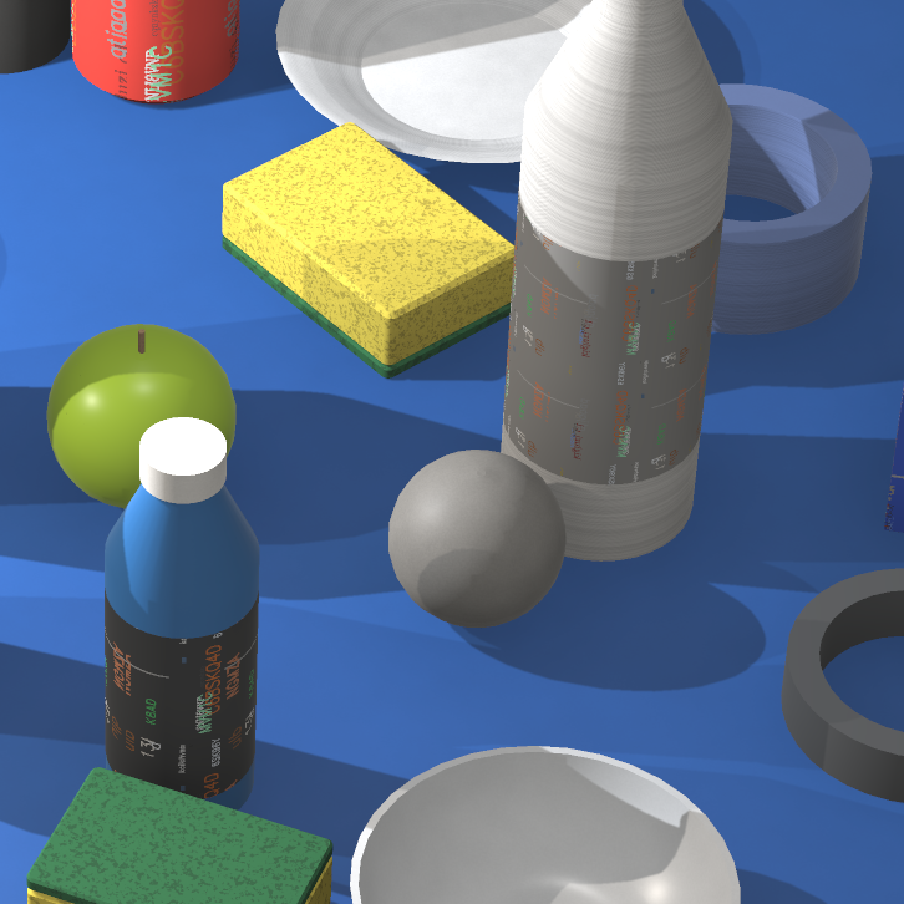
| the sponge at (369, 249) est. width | 0.08 m |
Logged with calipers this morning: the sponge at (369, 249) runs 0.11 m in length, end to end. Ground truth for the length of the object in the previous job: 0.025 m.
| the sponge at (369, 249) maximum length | 0.11 m |
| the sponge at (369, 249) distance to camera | 1.87 m |
